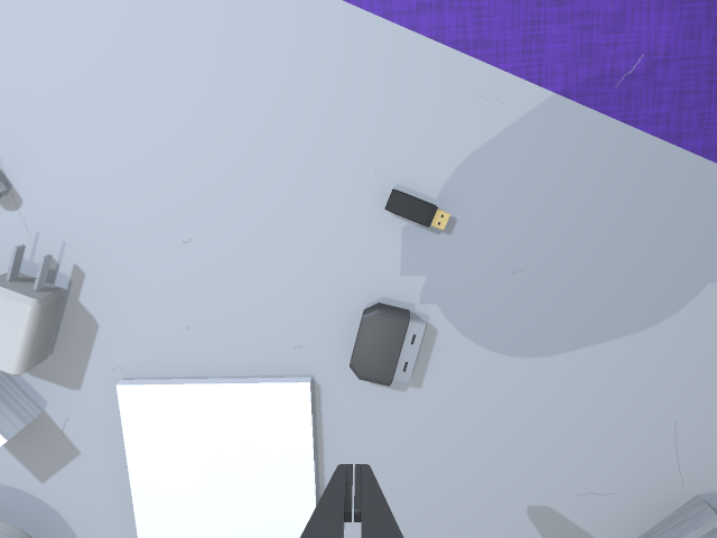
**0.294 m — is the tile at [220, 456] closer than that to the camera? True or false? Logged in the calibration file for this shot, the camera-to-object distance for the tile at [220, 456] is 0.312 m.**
false

